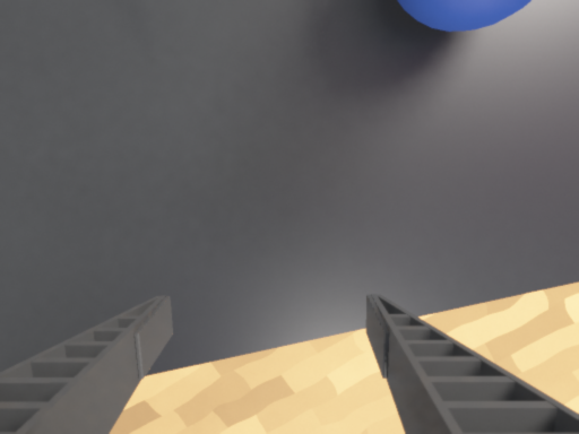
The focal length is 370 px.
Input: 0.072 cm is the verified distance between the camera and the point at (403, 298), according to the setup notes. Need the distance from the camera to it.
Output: 0.072 cm can't be right. It looks like about 20.2 cm.
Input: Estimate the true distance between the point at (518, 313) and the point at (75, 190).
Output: 24.6 cm
